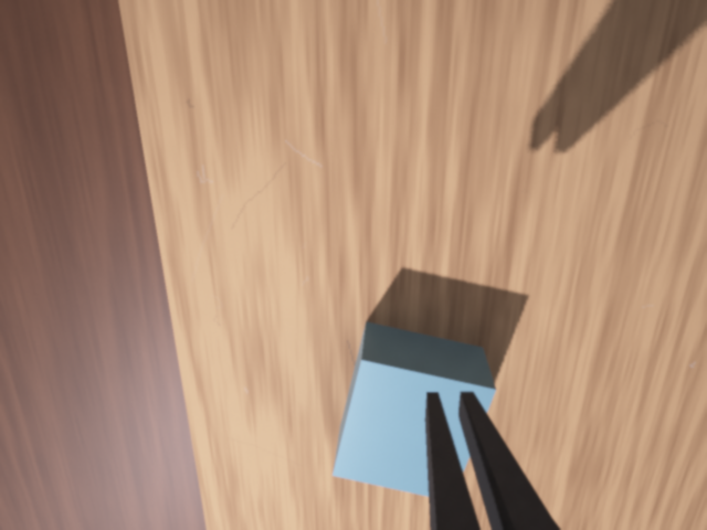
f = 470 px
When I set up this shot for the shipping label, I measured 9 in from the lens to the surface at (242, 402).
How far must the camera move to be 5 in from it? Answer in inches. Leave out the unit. 4
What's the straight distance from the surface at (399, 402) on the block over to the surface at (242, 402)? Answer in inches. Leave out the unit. 3.4
